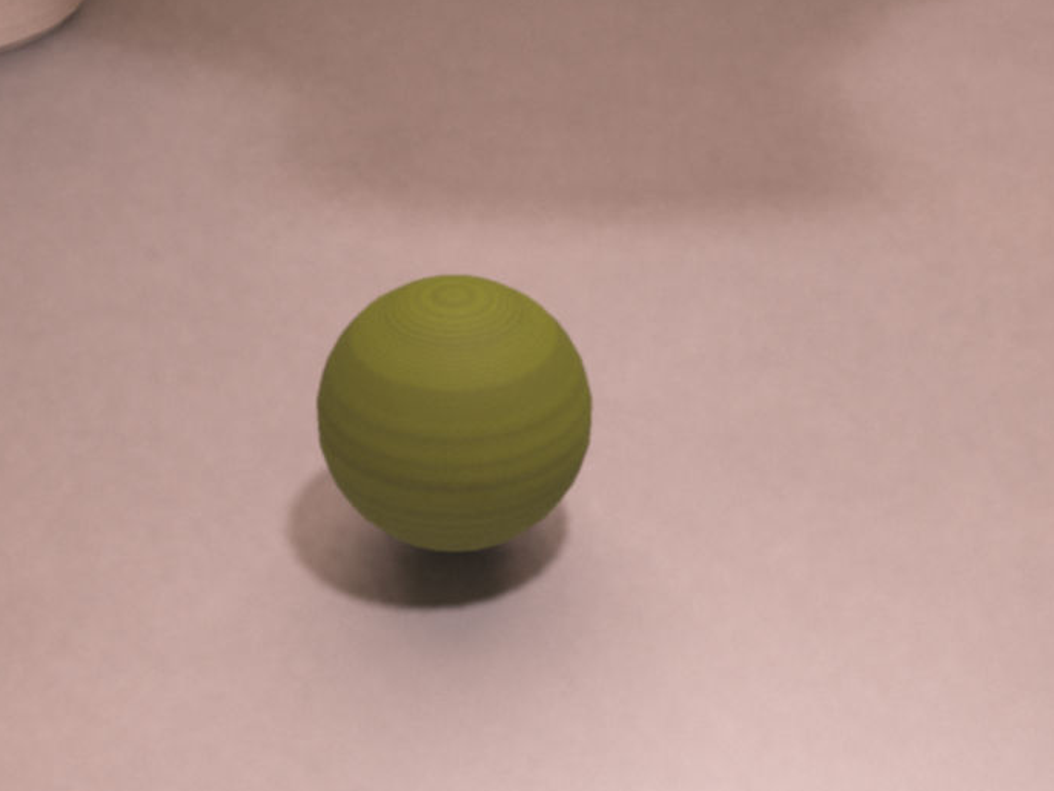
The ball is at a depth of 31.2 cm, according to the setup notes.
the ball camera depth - 31.2 cm
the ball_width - 5.5 cm
